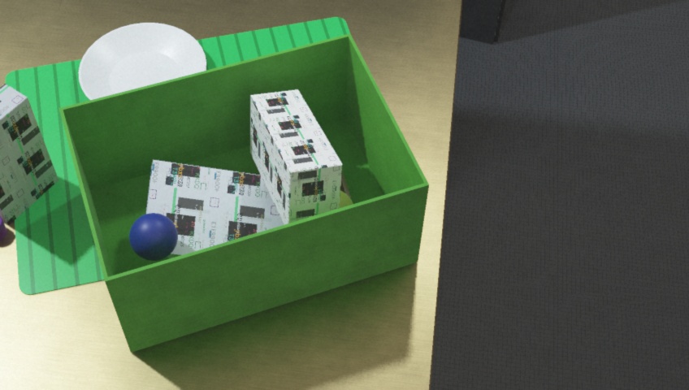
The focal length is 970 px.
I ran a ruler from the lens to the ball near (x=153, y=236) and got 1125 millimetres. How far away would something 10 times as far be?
11250 millimetres

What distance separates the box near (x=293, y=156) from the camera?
1140 millimetres

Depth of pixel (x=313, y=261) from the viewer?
1166 millimetres

